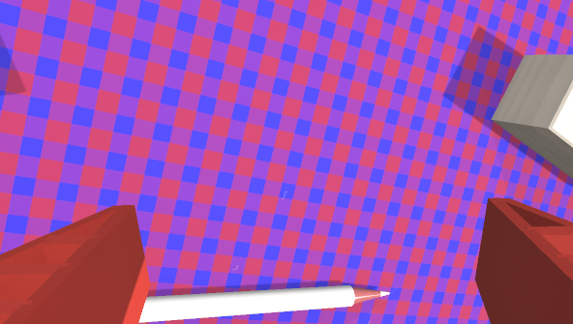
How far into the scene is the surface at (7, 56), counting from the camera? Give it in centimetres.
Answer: About 12.6 cm.
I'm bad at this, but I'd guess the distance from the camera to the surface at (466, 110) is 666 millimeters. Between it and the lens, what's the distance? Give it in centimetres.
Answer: About 18.1 cm.
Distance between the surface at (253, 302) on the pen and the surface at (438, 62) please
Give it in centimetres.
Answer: About 10.3 cm.
